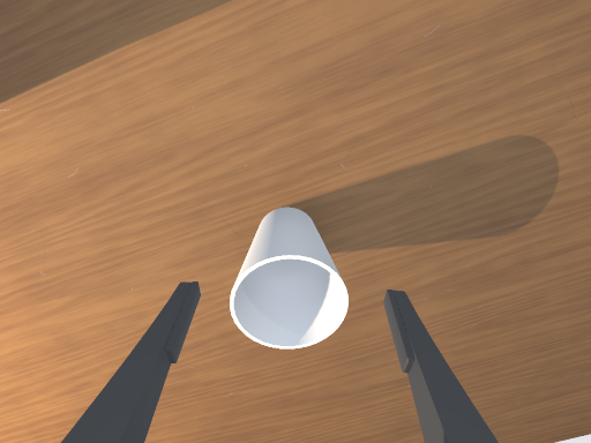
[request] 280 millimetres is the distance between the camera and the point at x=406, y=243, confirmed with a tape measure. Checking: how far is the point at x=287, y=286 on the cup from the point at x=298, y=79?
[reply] ~154 millimetres.
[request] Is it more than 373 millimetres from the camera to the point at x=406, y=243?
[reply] No.
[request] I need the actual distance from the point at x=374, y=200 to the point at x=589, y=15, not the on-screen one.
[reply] ~184 millimetres.
